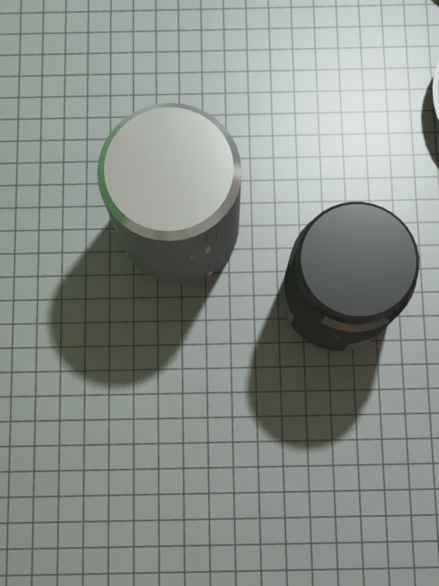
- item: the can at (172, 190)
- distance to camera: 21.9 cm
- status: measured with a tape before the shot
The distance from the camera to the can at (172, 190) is 21.9 cm.
